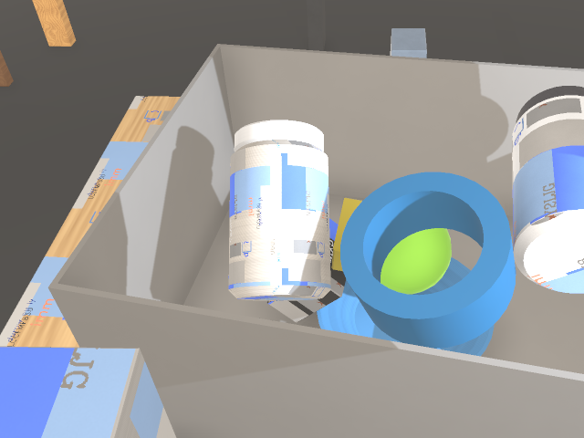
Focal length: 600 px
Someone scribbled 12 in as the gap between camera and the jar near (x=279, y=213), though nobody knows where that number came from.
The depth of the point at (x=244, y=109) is 23 in.
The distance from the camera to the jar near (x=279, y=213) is 16 in.
